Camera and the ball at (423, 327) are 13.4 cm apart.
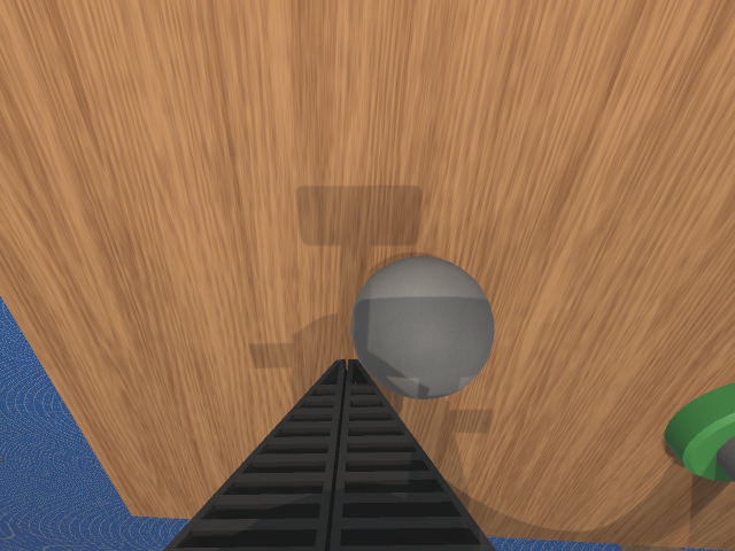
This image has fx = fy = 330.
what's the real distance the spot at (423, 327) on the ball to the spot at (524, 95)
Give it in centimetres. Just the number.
11.5

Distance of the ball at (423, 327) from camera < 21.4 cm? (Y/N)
Y

